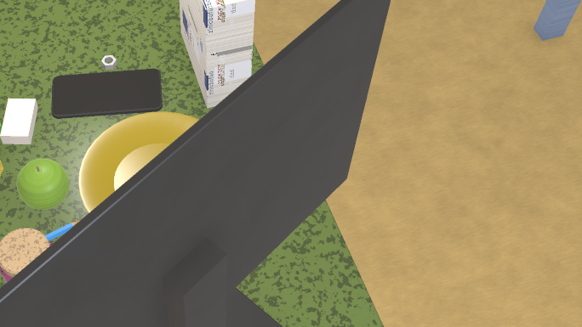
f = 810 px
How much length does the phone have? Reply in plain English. That's around 15.7 cm.
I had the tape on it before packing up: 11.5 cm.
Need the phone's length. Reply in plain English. 11.5 cm.
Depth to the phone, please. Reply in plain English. 84.4 cm from the camera.
